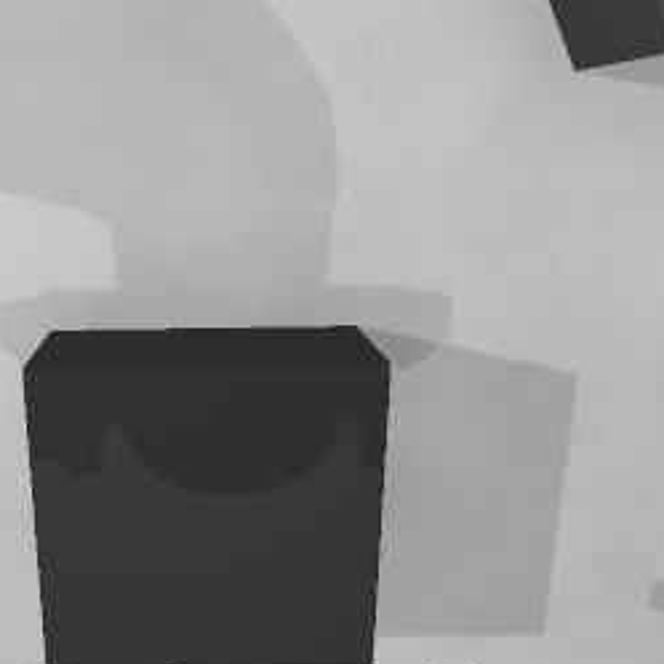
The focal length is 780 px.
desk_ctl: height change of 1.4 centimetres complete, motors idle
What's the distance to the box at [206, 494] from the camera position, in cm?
21.4 centimetres.

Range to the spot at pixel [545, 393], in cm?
27.7 centimetres.

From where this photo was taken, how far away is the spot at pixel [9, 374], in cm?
24.3 centimetres.

